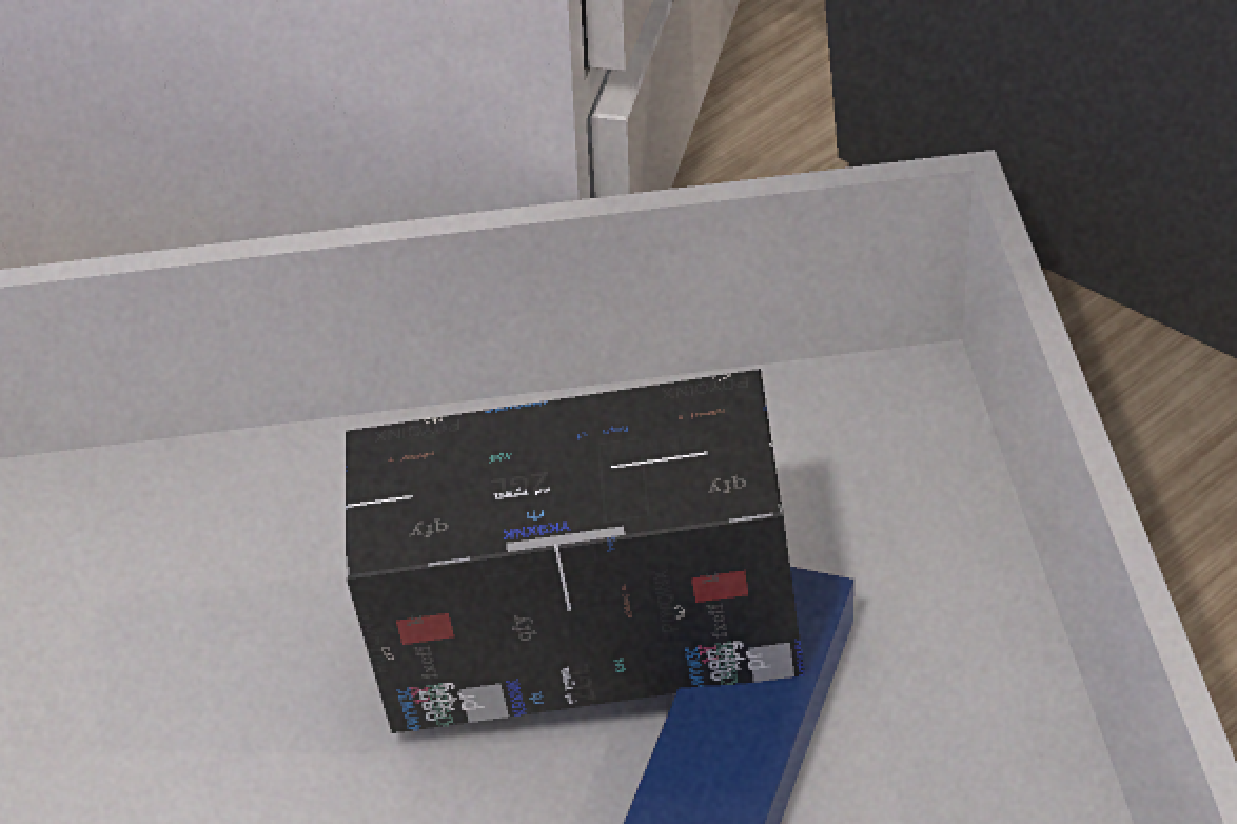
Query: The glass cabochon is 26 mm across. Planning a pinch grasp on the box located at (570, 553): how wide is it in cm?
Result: About 12.4cm.
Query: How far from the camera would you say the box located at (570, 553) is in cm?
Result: It's 81.9cm away.
